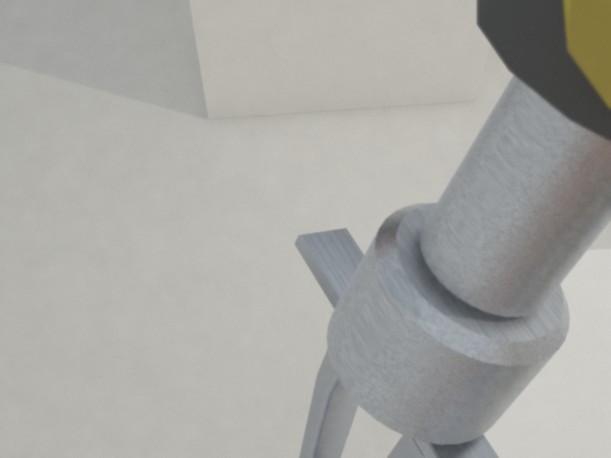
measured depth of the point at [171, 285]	1.671 m
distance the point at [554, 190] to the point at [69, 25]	1.964 m
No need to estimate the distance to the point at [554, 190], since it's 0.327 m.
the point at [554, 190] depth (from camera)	0.327 m
